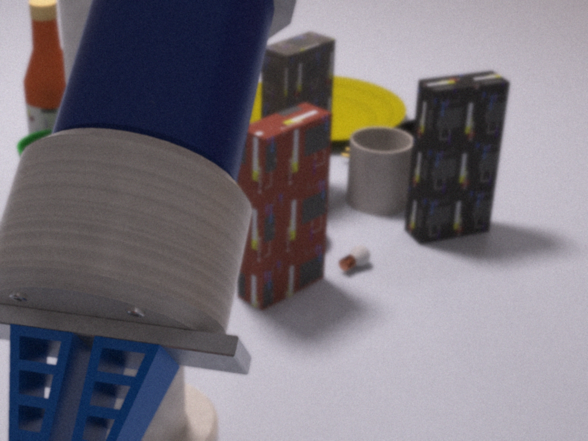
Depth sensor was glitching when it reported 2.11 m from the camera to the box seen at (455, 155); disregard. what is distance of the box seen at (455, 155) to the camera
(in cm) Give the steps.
Real size ≈ 19.0 cm
Edge pixels: (449, 239), (464, 73)
Size in pixels = √((464 − 449)² + (239 − 73)²) = 167 px
Focal length ≈ 1020 px
Depth = focal length × real size ÷ size in pixels = 1020 × 19.0 ÷ 167 = 116.0 cm
